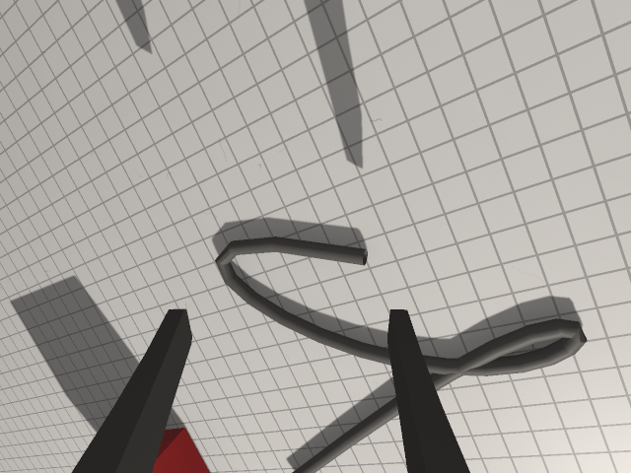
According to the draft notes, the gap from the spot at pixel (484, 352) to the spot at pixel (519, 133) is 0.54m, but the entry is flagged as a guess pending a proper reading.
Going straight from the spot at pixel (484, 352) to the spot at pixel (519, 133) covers 0.07m.
